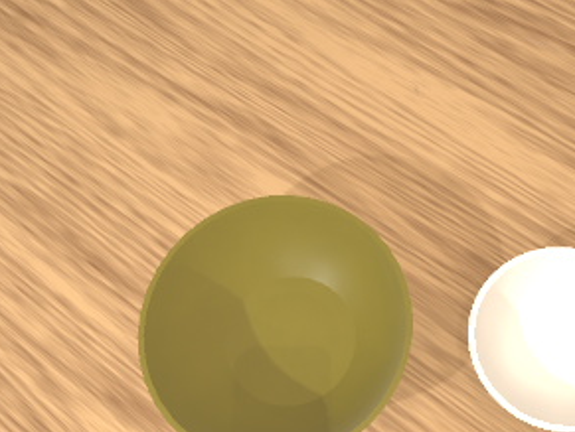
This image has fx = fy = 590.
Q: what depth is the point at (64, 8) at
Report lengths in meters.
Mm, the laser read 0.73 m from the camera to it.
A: 0.73
